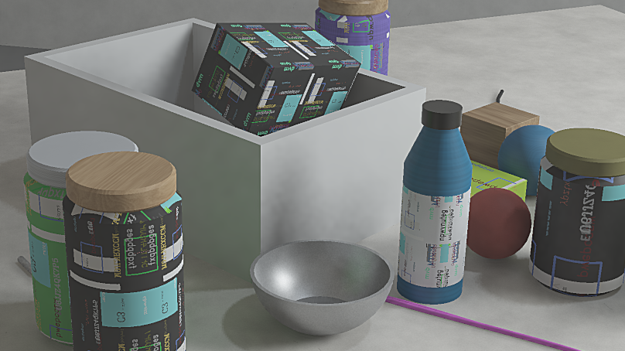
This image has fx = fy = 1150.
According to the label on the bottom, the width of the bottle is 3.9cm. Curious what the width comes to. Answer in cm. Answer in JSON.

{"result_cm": 3.9}

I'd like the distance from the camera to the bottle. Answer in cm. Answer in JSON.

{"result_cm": 65.3}

